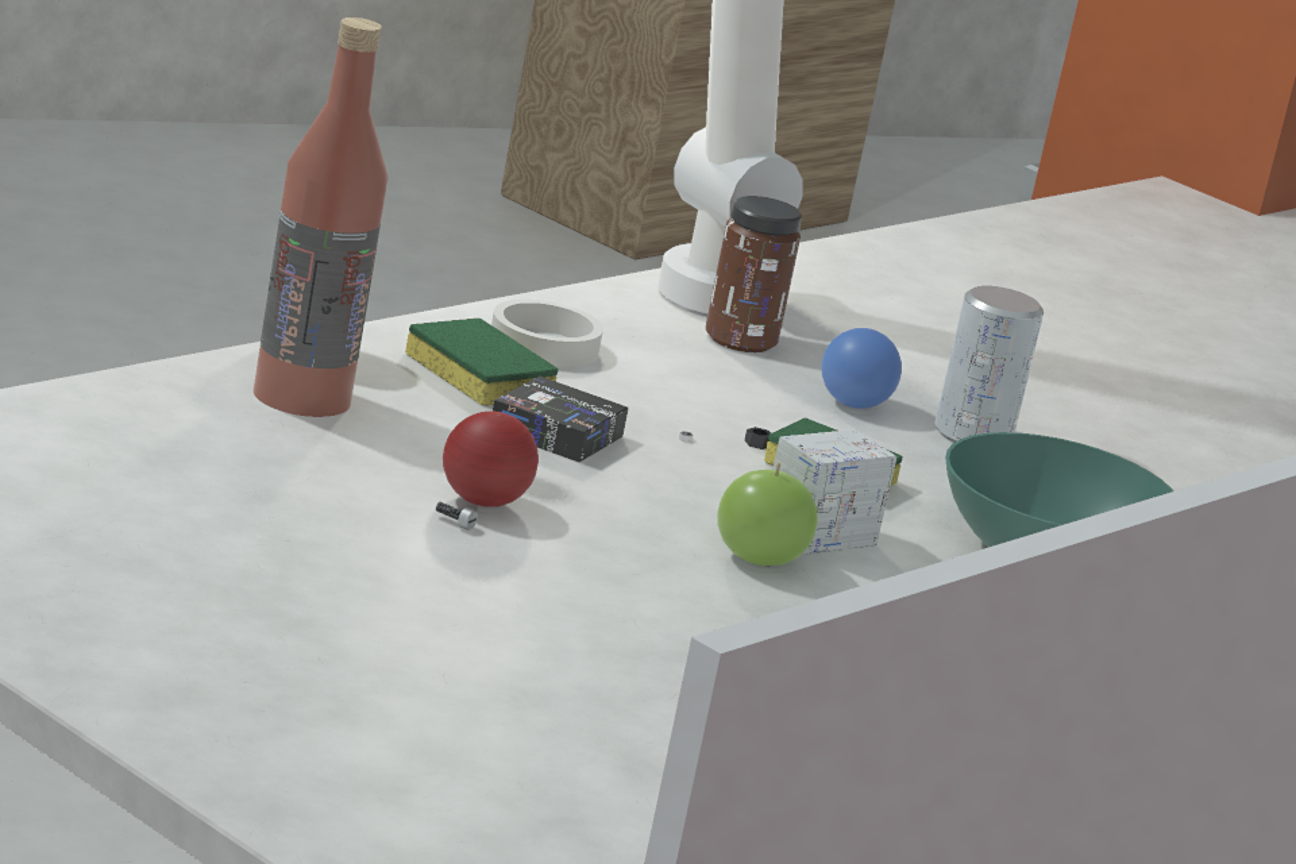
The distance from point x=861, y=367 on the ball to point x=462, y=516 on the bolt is 0.48 m.
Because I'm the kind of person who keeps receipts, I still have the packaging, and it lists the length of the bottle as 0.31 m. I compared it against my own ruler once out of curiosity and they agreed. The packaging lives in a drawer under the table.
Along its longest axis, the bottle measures 0.31 m.
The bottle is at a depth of 2.62 m.
